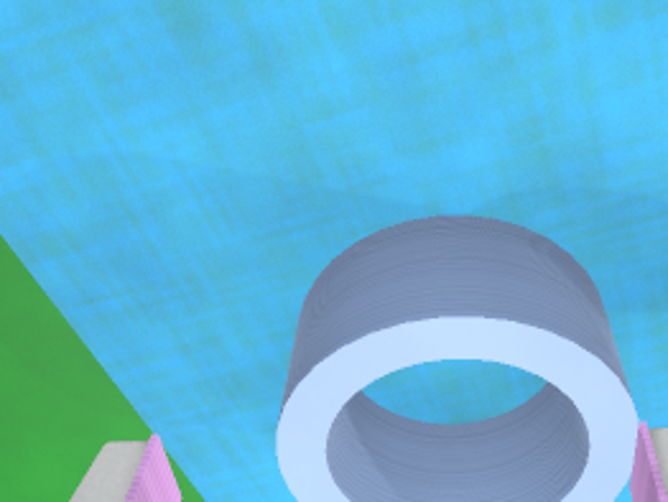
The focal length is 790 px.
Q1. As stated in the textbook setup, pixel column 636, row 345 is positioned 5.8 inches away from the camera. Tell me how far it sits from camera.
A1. 5.8 inches

